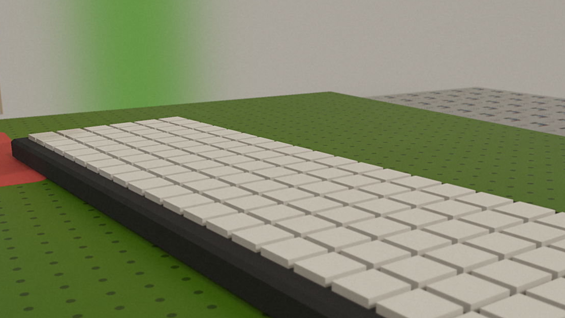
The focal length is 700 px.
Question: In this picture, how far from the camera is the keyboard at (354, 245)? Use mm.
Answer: 237 mm

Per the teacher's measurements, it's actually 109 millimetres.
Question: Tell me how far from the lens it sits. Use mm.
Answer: 109 mm

